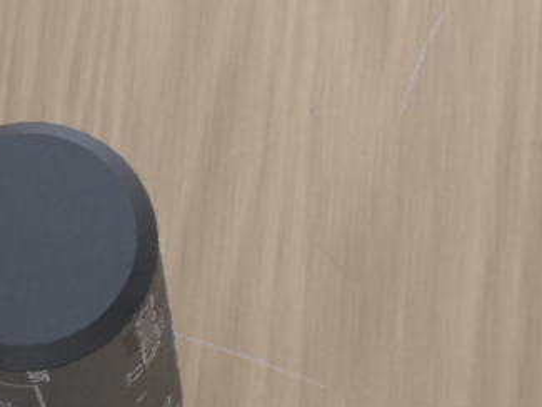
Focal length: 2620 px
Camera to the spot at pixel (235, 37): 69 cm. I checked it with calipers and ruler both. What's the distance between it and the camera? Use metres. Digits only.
0.69

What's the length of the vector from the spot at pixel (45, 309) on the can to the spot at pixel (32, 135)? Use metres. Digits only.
0.037

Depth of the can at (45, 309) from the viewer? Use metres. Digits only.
0.526

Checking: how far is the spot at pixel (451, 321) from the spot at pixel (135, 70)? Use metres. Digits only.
0.106

